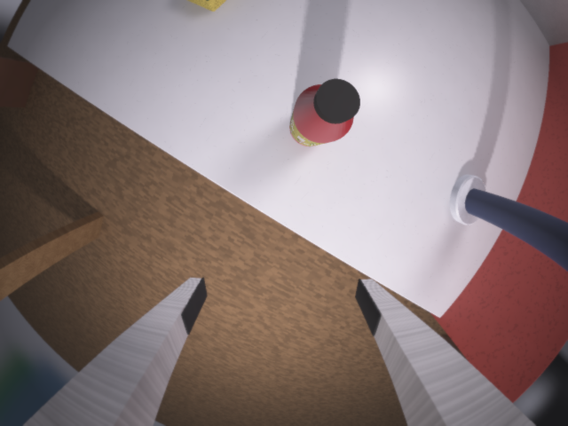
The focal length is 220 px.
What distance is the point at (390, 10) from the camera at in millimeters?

227 mm

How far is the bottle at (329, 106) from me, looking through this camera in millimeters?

130 mm

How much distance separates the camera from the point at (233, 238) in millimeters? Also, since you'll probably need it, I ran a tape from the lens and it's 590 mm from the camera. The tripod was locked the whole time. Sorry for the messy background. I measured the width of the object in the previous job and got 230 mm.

590 mm

